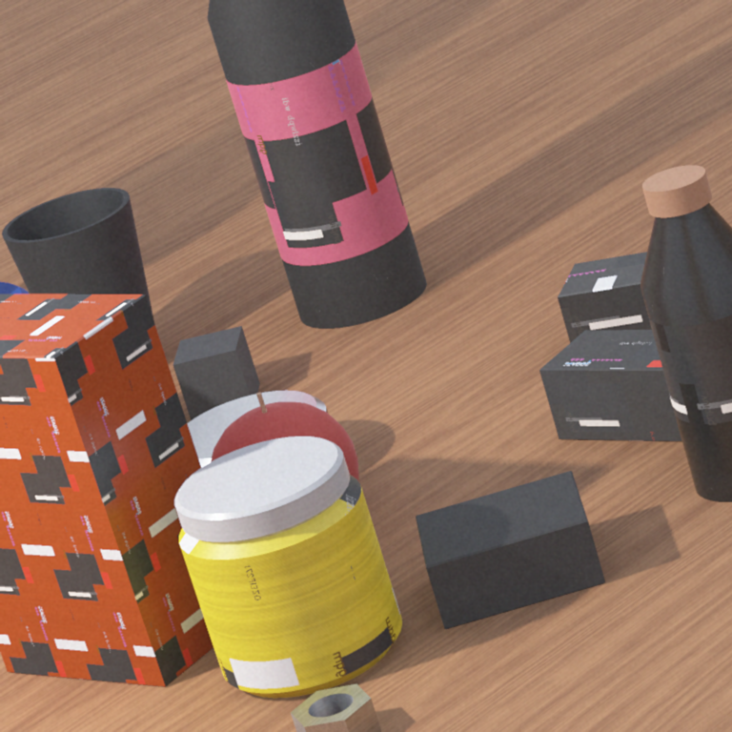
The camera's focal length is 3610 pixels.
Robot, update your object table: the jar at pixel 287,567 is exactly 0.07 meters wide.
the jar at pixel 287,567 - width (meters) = 0.07
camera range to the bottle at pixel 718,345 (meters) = 1.37
